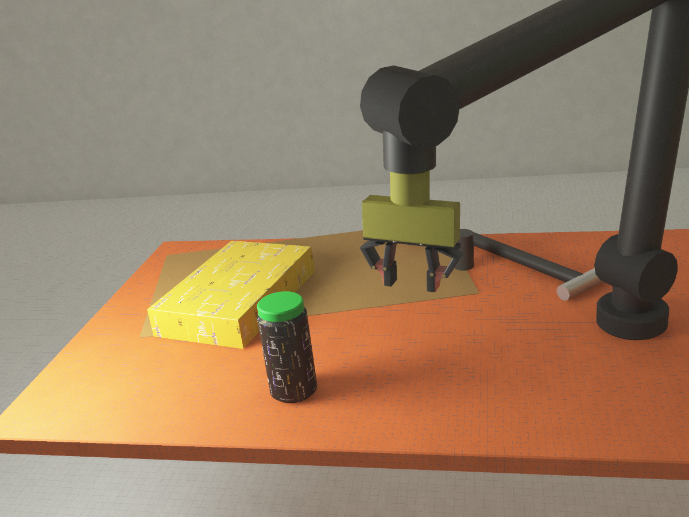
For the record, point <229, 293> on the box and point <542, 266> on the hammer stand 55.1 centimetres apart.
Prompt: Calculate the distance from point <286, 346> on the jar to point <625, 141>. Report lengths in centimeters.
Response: 299.7 centimetres

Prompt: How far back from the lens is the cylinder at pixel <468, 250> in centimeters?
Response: 135.3 centimetres

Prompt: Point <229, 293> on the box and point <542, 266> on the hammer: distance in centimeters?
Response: 55.1 centimetres

